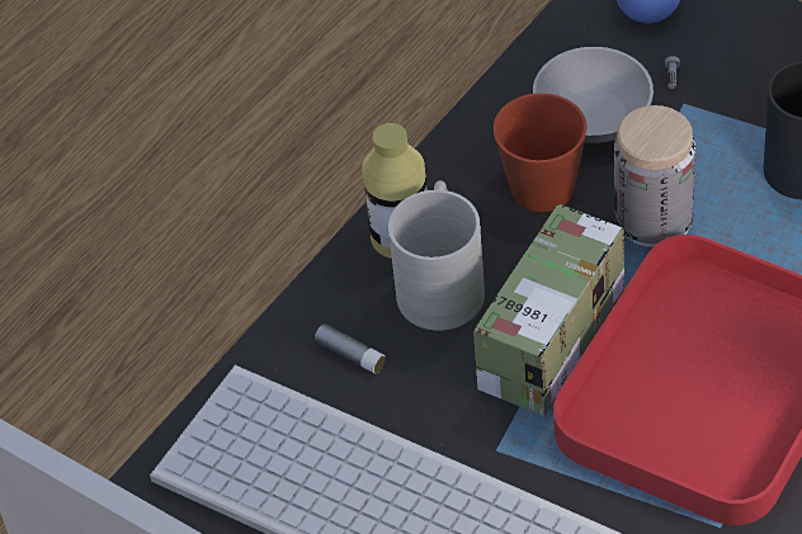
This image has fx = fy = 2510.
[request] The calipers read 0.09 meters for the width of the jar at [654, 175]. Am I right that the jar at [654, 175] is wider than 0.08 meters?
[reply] Yes.
